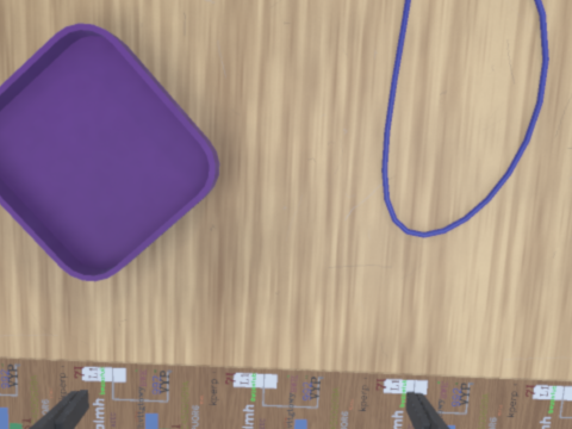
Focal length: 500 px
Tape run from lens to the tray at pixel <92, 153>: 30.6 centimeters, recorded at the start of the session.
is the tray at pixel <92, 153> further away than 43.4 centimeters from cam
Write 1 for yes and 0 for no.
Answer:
0
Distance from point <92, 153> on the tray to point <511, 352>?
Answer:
29.4 centimeters
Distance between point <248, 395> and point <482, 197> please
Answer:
103.4 centimeters
